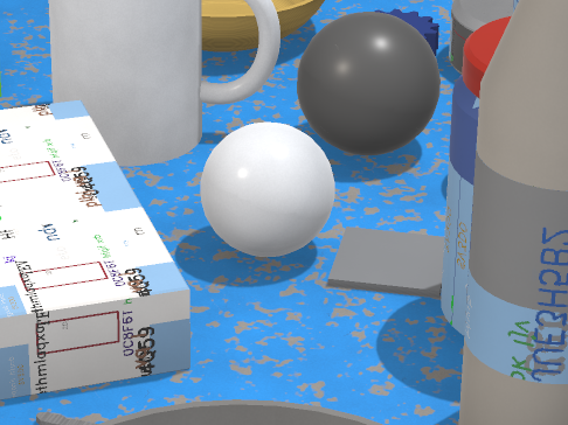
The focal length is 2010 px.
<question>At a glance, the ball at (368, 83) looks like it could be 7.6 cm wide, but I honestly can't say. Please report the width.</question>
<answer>About 6.5 cm</answer>
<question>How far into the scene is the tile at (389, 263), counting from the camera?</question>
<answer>About 84.3 cm</answer>
